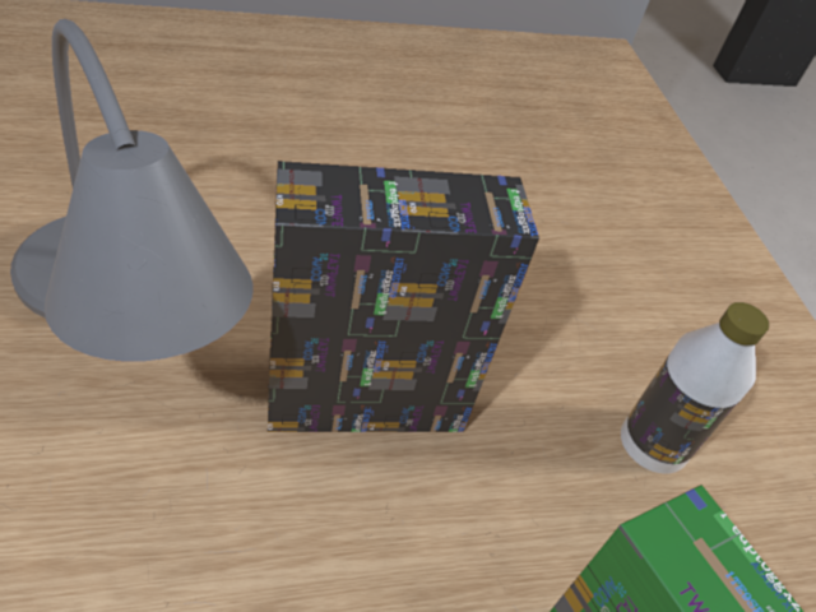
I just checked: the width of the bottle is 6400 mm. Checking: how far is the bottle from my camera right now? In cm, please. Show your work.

6400 mm can't be right, so I'll go by the picture.
Actual size: about 5.9 cm
Endpoints: (666, 359), (730, 412)
Apparent size = sqrt((730 - 666)^2 + (412 - 359)^2) = 83 px
Focal length: about 750 px
Depth = focal length * actual size / apparent size = 750 * 5.9 / 83 = 53.3 cm
